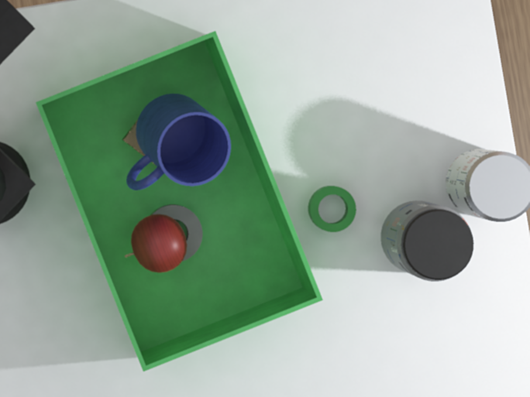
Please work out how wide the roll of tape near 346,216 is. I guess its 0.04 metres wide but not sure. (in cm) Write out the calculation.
Depth ~ 226.5 cm
Opposite edges: (315, 191), (349, 225)
Span in pixels = sqrt((349 - 315)**2 + (225 - 191)**2) = 48 px
Focal length ~ 2100 px
Actual span = depth * span in pixels / focal length = 226.5 * 48 / 2100 = 5.2 cm
